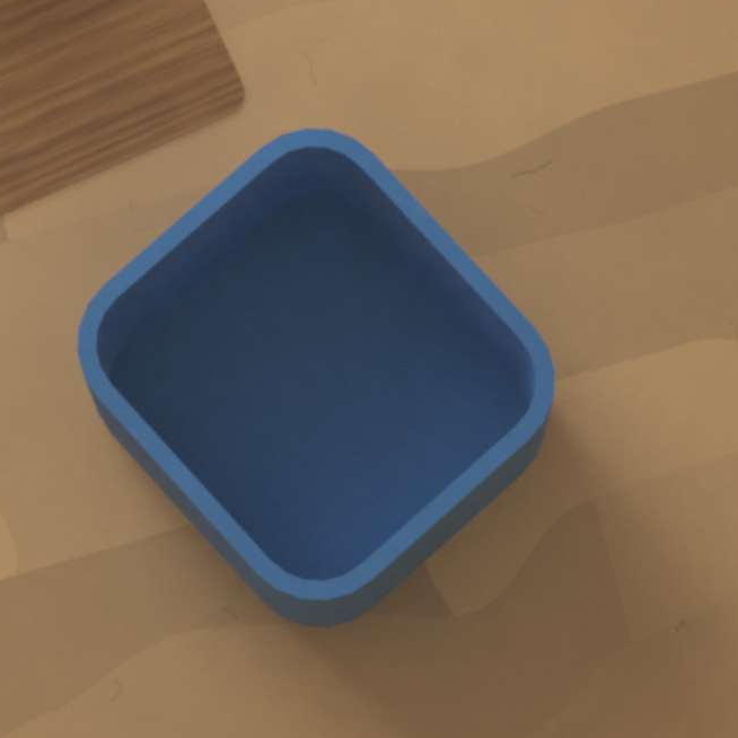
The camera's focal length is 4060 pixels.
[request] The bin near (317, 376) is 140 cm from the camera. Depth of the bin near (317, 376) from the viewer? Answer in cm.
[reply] 140 cm.
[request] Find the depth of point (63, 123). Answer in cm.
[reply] 142 cm.
